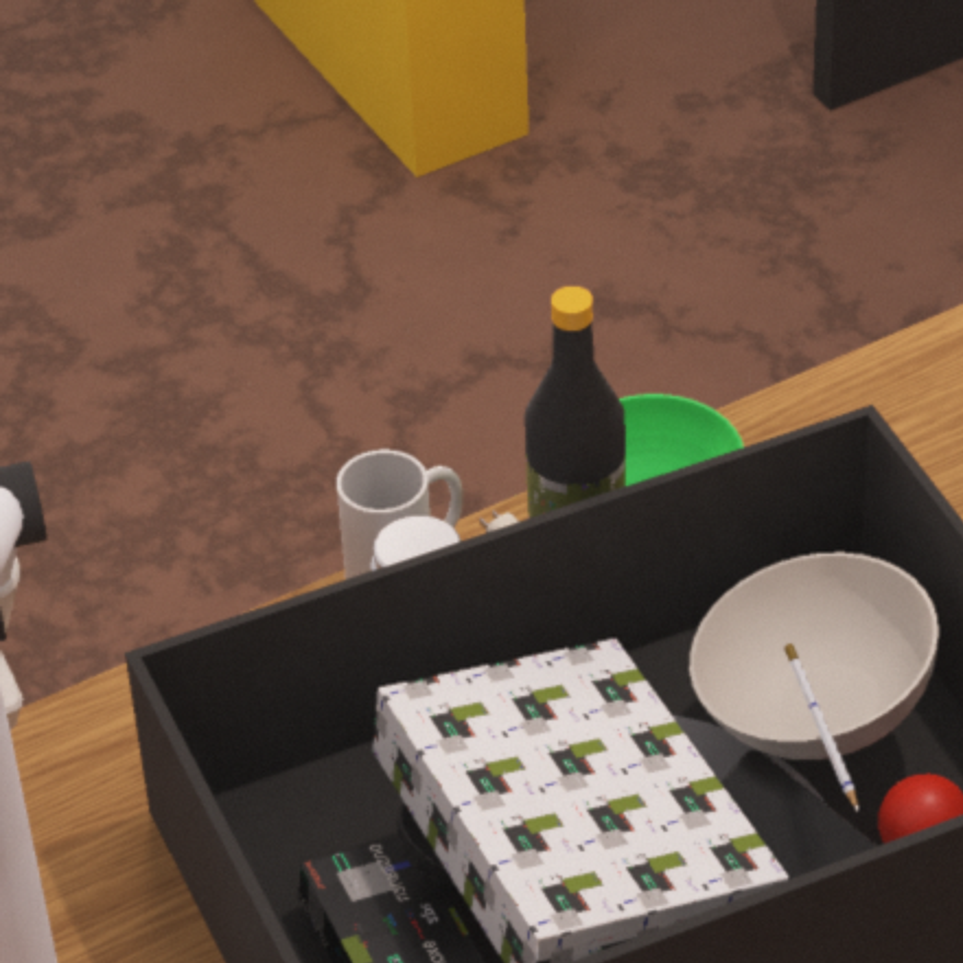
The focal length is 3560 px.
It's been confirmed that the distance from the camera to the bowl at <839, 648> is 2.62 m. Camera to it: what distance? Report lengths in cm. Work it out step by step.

Distance ≈ 262.0 cm (from the question)
No estimate is needed, so the answer is 262.0 cm.
